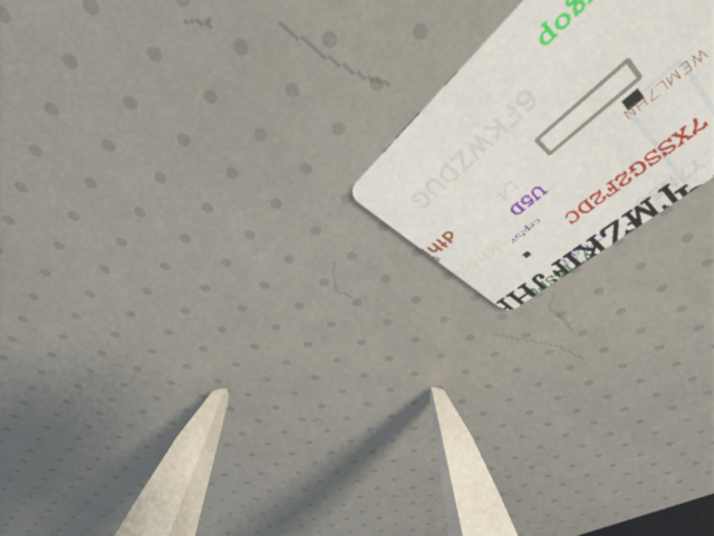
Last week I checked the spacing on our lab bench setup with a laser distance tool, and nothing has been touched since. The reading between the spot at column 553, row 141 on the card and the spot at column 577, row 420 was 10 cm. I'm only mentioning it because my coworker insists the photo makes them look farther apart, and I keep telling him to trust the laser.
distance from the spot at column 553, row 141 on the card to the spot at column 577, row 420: 10 cm
